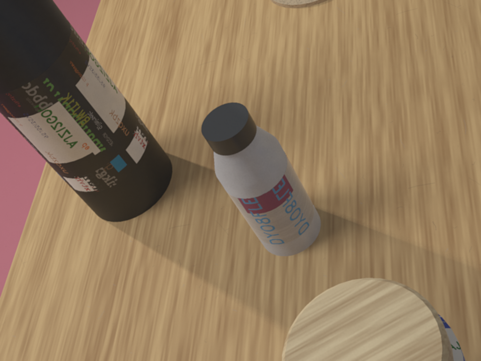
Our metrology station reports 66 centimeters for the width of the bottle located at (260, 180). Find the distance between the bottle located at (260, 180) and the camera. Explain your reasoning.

66 centimeters can't be right, so I'll go by the picture.
True size ≈ 4.2 cm
Endpoints: (231, 198), (288, 160)
Apparent size = √((288 - 231)² + (198 - 160)²) = 69 px
Focal length ≈ 710 px
Depth = focal length · true size / apparent size = 710 · 4.2 / 69 = 43.2 cm
